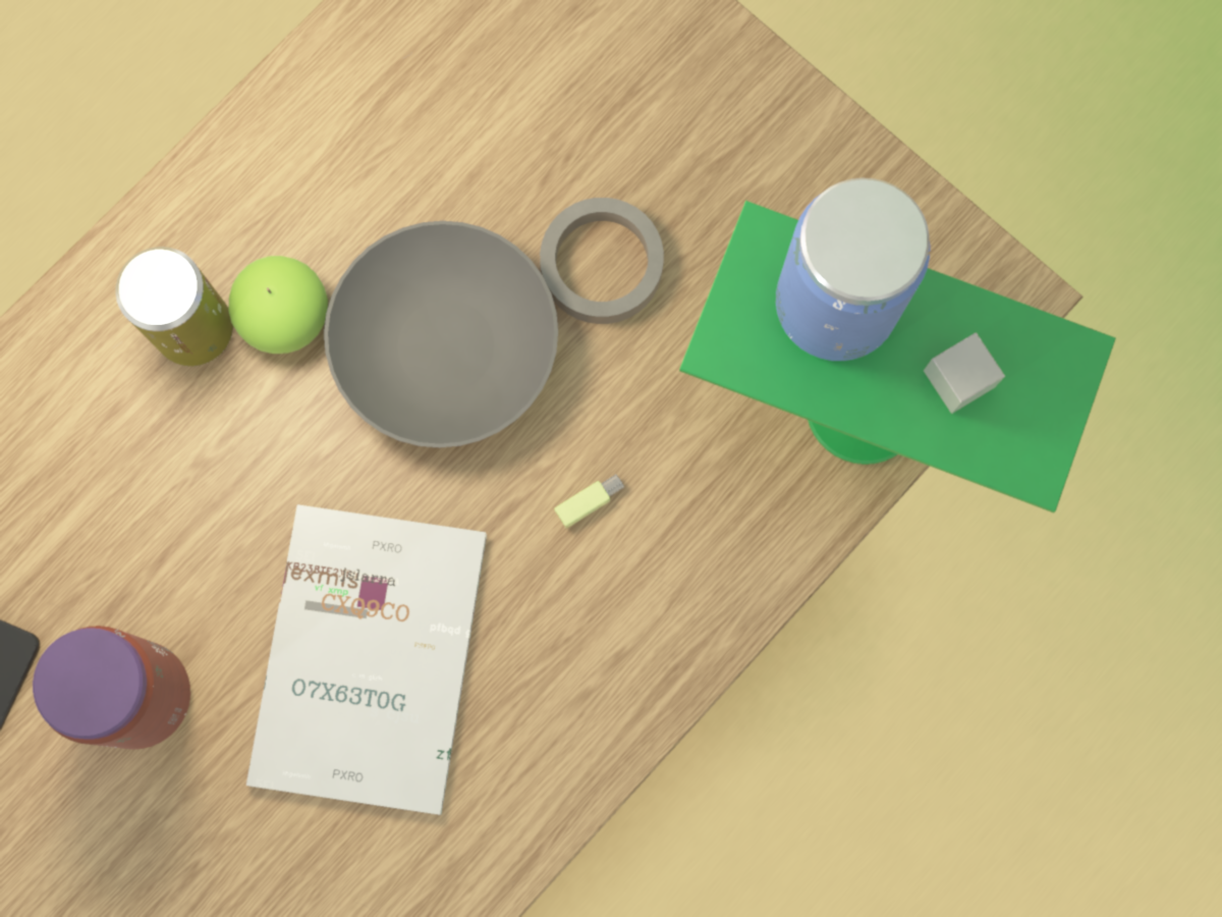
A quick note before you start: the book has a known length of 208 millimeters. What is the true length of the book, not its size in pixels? 208 millimeters
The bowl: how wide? about 174 millimeters
